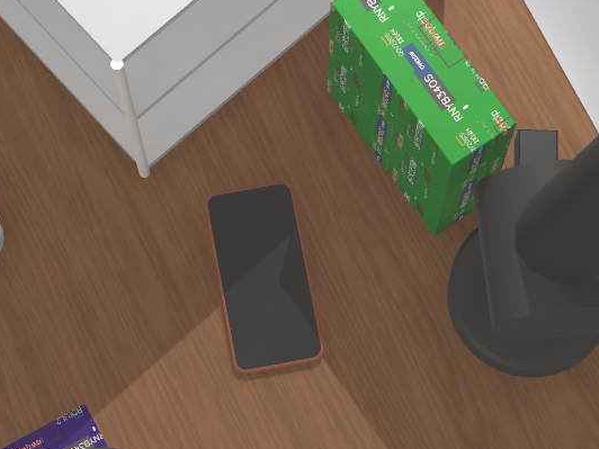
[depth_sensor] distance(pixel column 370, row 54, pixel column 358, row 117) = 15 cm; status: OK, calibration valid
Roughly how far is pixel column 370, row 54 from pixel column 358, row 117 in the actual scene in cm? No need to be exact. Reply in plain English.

Straight line: 15 cm.

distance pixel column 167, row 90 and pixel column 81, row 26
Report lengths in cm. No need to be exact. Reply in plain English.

It comes to 13 cm.

